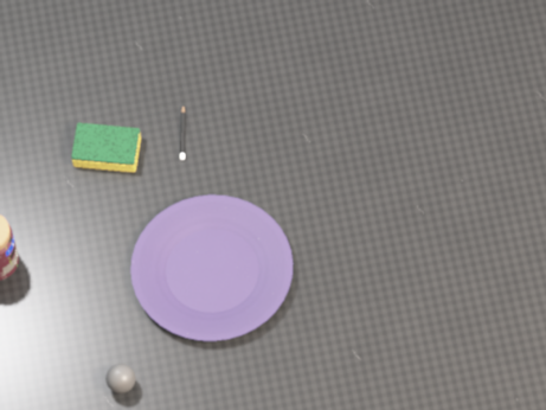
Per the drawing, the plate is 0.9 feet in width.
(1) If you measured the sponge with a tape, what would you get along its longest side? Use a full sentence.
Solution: Along its longest axis, the sponge measures 0.4 feet.
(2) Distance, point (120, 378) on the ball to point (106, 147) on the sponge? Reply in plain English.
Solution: Straight-line distance, point (120, 378) on the ball to point (106, 147) on the sponge: 1.5 feet.
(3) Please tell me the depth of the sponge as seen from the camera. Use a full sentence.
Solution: Relative to the camera, the sponge sits at a depth of 15.6 feet.
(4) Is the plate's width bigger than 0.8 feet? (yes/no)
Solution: yes
